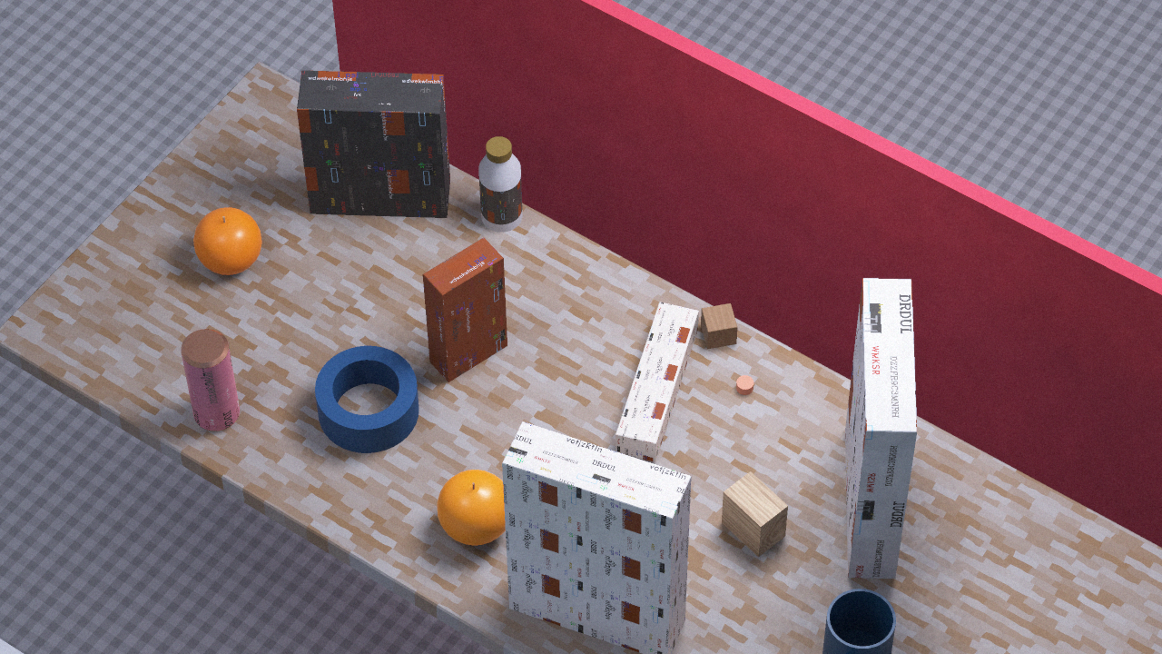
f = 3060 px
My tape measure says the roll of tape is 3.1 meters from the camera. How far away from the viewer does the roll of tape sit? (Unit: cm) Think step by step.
Depth = 310.0 cm (from the question)
No estimate is needed, so the answer is 310.0 cm.
